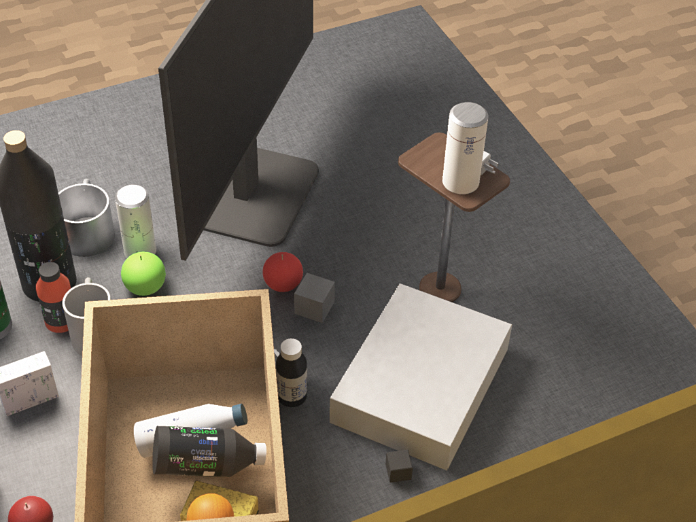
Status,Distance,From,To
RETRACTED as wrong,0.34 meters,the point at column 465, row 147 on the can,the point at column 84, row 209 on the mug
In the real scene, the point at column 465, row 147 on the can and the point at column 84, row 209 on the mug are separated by 0.72 meters, point to point.
